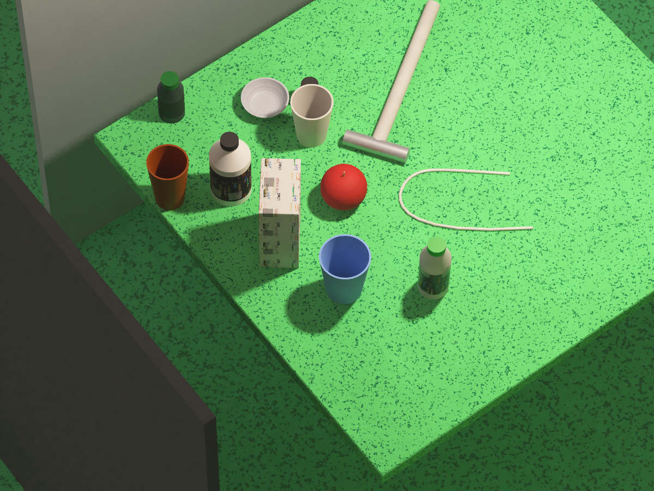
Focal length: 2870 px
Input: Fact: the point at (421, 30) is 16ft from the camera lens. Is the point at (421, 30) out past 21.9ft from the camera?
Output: no
